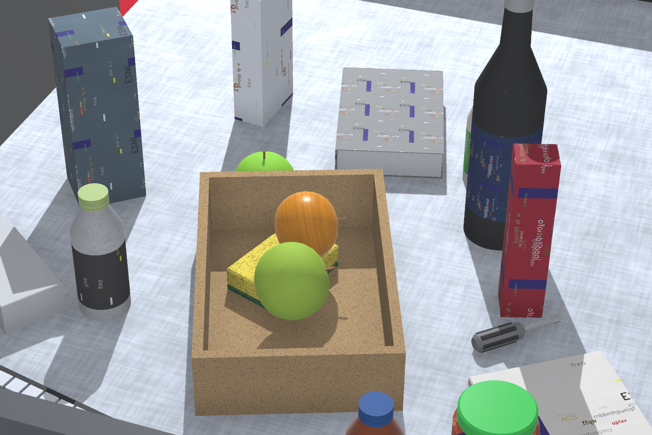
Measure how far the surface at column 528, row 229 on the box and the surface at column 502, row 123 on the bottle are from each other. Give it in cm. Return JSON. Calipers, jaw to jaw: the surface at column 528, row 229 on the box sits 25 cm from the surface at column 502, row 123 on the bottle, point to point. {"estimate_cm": 25}
